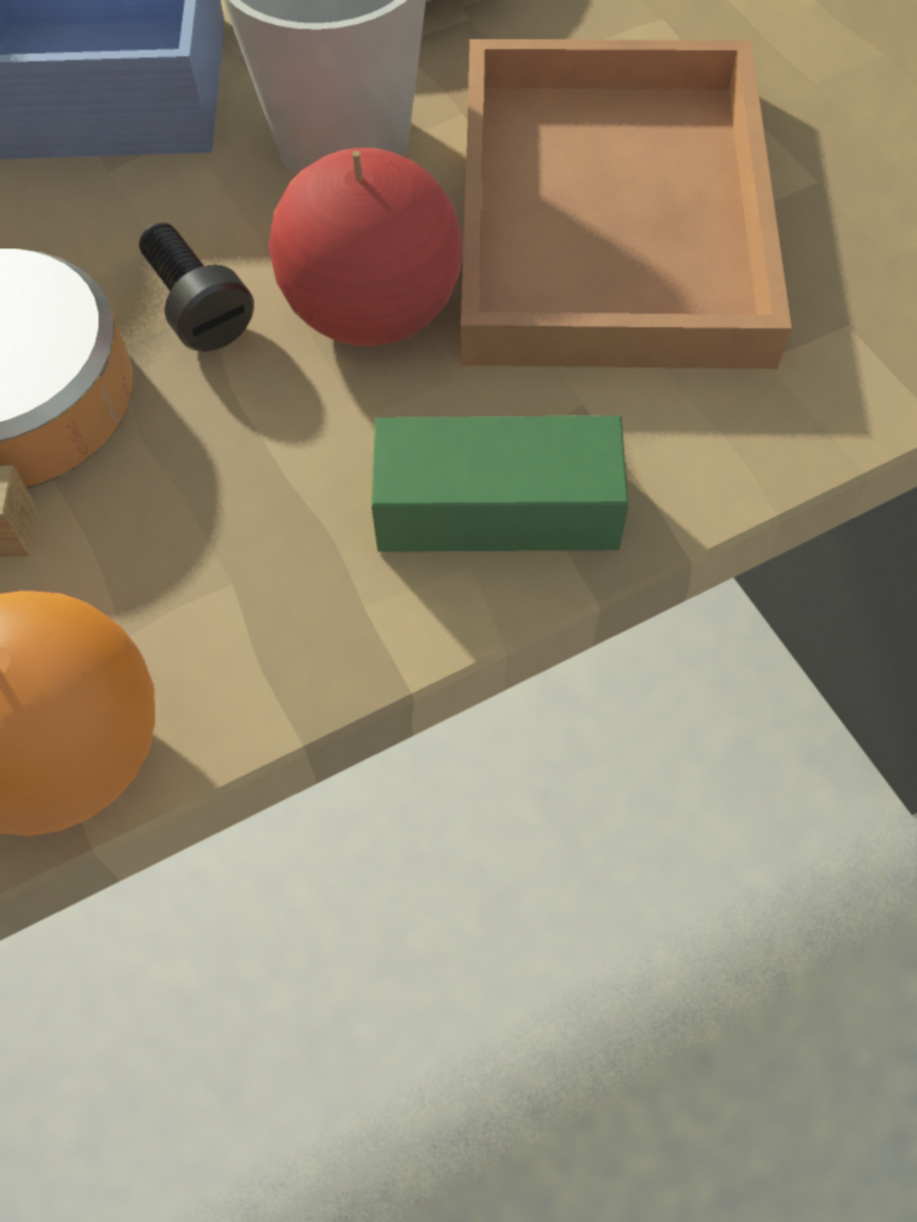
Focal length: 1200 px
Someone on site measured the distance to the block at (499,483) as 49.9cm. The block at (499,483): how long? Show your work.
Depth ≈ 49.9 cm (given)
Edges: (372, 484), (626, 482)
Apparent size = √((626 − 372)² + (484 − 482)²) = 254 px
Actual size = depth × apparent size / focal length = 49.9 × 254 / 1200 = 10.6 cm
